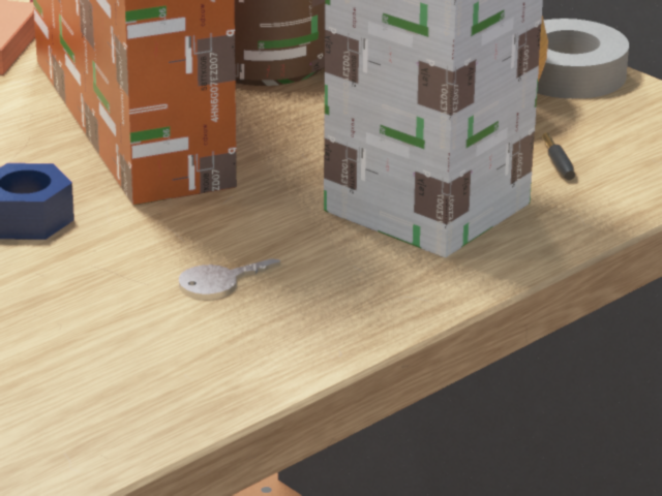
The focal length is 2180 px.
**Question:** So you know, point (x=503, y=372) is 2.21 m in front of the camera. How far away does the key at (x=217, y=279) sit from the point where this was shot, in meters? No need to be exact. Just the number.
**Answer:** 1.16

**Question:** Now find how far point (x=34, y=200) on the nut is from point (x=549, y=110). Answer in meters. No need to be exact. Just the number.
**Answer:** 0.35

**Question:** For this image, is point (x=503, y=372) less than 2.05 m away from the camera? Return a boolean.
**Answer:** false

